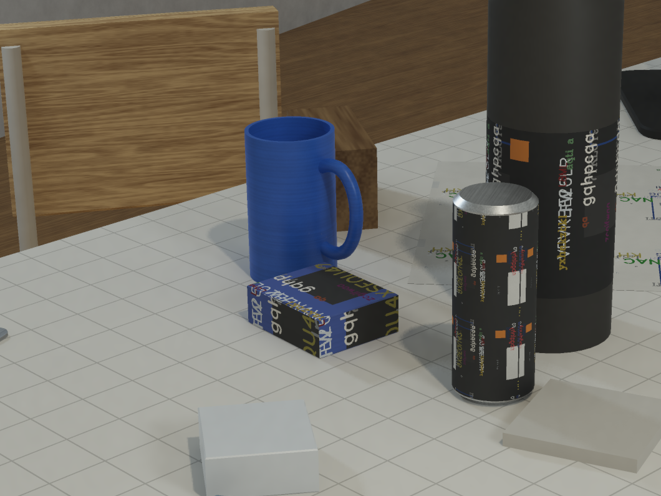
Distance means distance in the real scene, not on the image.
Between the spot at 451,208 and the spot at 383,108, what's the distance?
369.8 centimeters.
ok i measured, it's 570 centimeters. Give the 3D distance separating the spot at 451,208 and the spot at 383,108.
570 centimeters.
